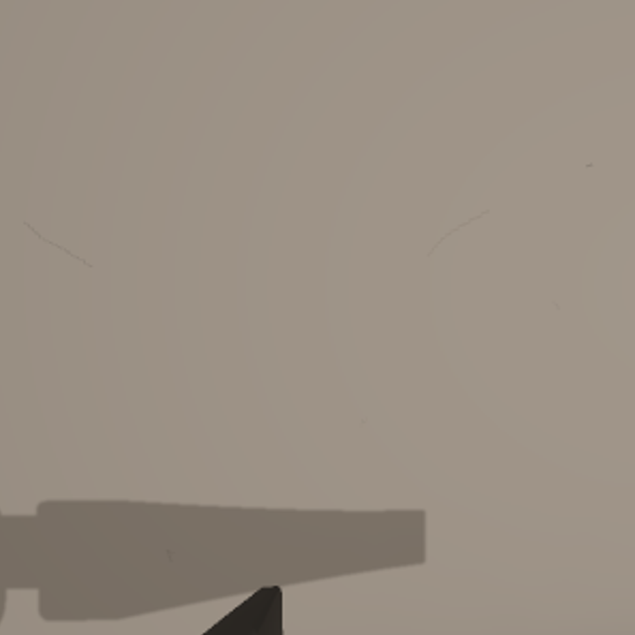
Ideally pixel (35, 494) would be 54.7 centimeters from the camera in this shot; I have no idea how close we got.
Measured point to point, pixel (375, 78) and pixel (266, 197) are 3.4 centimeters apart.
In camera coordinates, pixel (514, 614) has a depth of 15.5 centimeters.
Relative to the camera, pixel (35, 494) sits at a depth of 16.6 centimeters.
